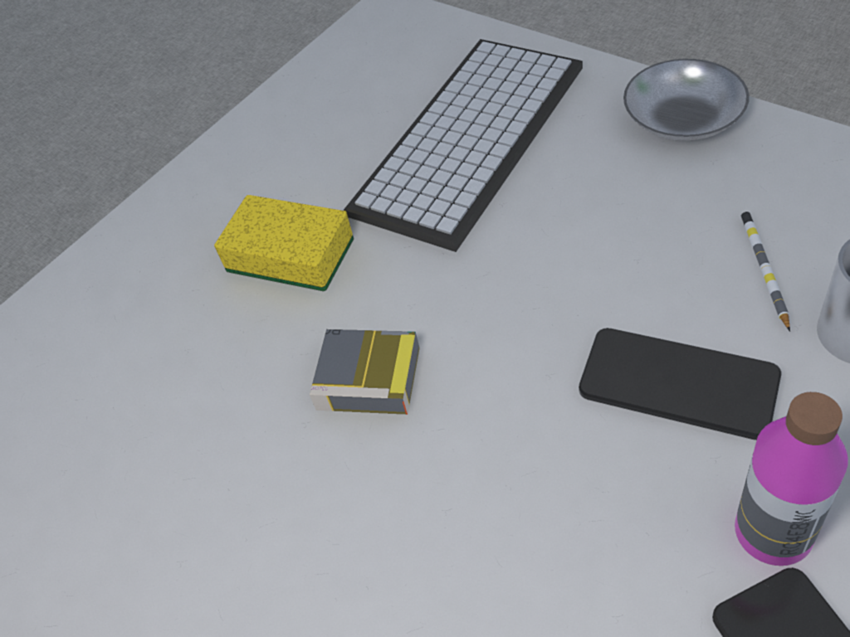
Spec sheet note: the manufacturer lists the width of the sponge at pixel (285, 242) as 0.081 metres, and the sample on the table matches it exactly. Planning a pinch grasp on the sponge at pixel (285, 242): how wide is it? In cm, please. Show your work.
Physical size = 8.1 cm (from the question)
Answer: 8.1 cm
